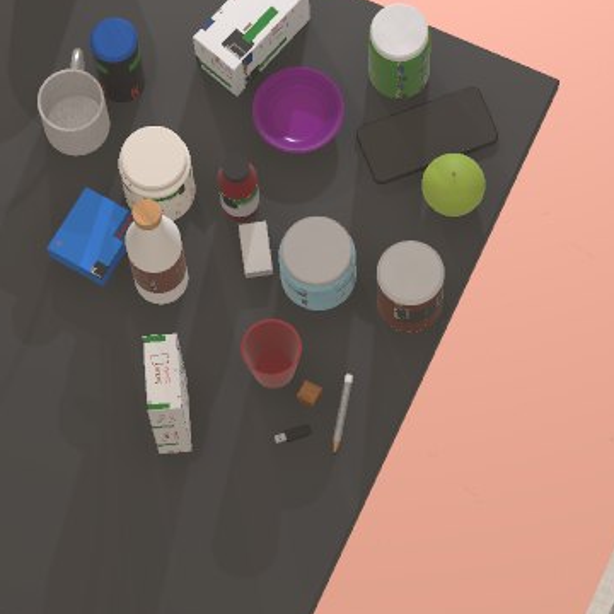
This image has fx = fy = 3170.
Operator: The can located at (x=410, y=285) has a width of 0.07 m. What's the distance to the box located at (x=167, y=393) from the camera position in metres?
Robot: 3.32 m
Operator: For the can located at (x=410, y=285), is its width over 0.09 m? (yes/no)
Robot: No
